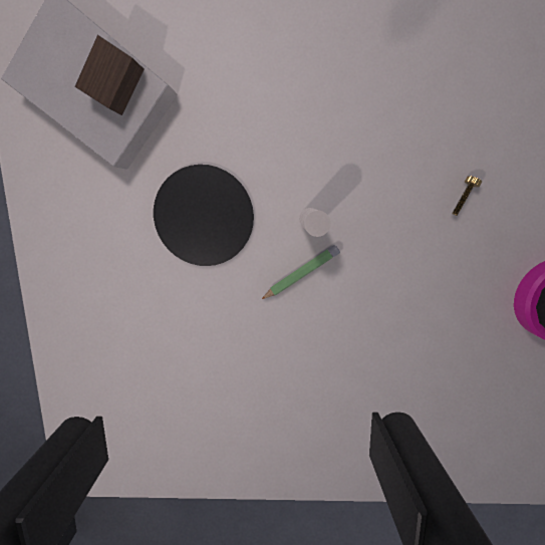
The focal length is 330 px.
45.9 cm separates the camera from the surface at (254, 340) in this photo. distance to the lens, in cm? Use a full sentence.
The depth of the surface at (254, 340) is 45.9 cm.
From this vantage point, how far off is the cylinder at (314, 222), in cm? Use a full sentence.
The depth of the cylinder at (314, 222) is 33.8 cm.
